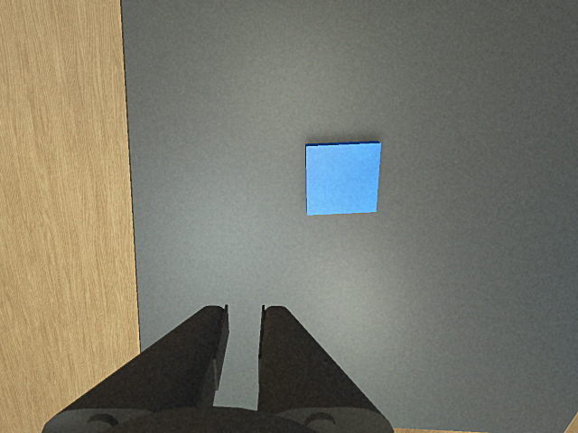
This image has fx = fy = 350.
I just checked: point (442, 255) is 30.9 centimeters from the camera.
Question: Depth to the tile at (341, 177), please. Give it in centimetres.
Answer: 26.7 cm

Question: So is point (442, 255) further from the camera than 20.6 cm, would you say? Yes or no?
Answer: yes

